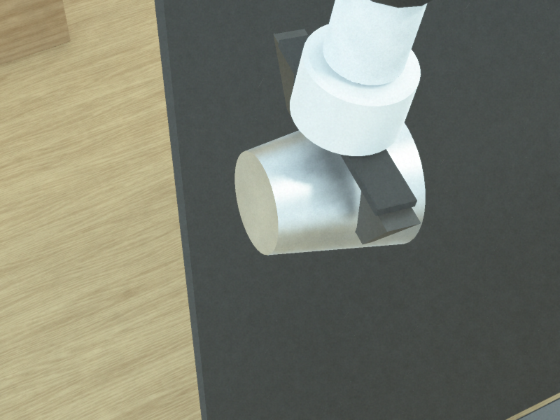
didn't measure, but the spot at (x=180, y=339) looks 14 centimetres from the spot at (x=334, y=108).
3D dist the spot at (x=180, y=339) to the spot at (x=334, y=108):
140 centimetres
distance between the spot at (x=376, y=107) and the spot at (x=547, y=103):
71 centimetres
